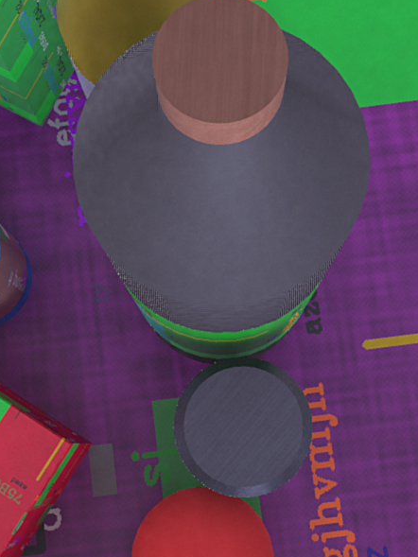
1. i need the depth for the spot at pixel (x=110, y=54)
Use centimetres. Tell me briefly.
Looks like 39.3 cm.
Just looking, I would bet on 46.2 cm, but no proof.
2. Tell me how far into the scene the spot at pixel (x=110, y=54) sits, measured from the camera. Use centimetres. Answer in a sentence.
That's 39.3 cm.
